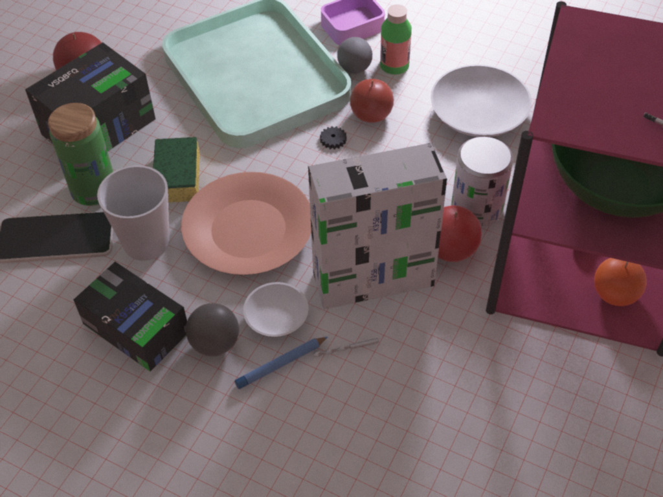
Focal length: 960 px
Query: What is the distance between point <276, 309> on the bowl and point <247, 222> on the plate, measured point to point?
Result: I get 154 millimeters.
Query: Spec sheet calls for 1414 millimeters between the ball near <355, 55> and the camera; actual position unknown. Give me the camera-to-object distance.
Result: Looks like 1495 millimeters.
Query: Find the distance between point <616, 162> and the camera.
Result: It's 1185 millimeters away.
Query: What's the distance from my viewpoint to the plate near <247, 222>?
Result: I'd estimate 1350 millimeters.
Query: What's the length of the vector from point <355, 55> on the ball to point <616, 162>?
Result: Around 482 millimeters, point to point.
